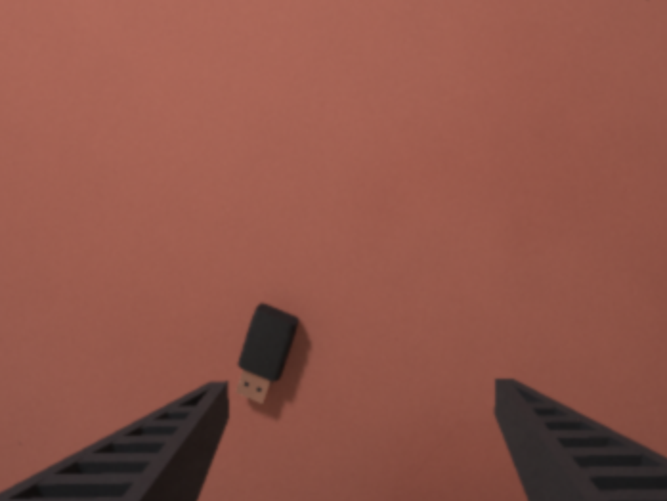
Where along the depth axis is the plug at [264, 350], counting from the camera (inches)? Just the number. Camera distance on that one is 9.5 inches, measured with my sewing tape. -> 9.5
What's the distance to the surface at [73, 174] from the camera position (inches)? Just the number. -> 9.8
